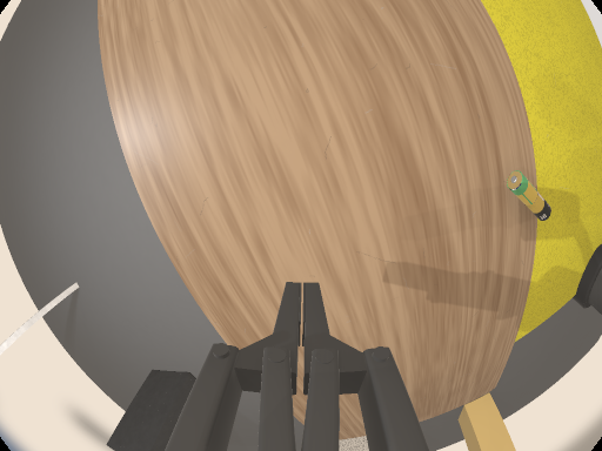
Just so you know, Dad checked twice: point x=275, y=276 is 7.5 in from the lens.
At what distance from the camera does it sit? 7.5 in
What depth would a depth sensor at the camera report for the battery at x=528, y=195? 5.1 in
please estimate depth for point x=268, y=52 5.2 in
